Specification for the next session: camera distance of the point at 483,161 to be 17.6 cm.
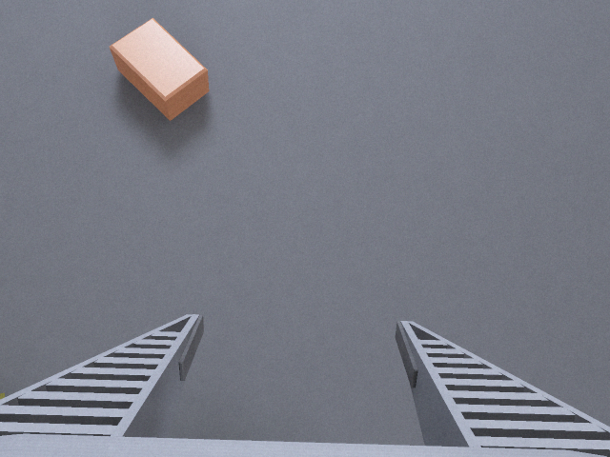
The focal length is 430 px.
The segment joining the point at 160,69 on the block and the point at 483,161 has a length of 22.1 cm.
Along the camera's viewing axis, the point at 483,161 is 30.2 cm out.
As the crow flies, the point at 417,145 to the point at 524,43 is 13.6 cm.
